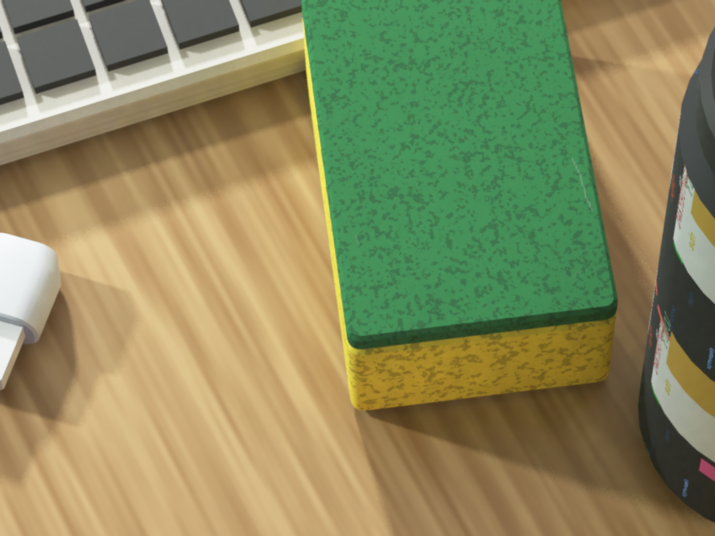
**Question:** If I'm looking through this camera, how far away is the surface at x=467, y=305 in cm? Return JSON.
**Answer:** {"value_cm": 64.9}

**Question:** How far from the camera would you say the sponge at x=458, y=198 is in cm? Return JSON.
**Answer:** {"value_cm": 66.2}

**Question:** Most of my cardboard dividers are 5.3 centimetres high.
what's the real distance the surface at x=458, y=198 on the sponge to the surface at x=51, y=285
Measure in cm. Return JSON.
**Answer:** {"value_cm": 10.3}

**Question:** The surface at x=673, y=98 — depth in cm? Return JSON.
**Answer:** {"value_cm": 72.1}

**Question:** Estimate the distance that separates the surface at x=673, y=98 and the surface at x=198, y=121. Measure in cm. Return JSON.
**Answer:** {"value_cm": 12.1}

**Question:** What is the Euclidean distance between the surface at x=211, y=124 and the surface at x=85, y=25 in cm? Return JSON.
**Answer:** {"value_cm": 4.1}

